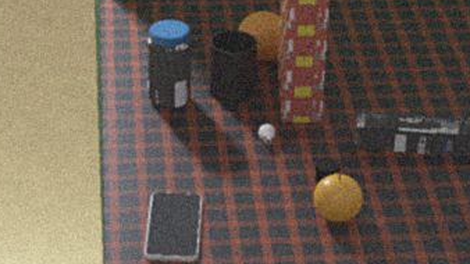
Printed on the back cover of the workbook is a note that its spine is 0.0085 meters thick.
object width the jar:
0.06 meters
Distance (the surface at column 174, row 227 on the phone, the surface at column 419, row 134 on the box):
0.4 meters
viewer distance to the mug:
2.29 meters
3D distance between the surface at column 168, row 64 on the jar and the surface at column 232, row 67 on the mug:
0.1 meters
